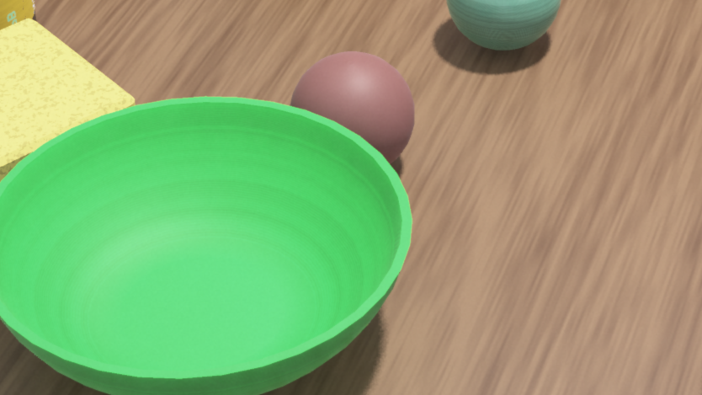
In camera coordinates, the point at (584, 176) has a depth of 26.3 inches.
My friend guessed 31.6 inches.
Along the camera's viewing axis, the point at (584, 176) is 26.3 inches out.
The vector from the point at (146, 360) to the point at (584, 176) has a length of 6.7 inches.
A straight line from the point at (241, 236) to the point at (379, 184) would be 2.2 inches long.
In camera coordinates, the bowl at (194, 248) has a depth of 25.1 inches.
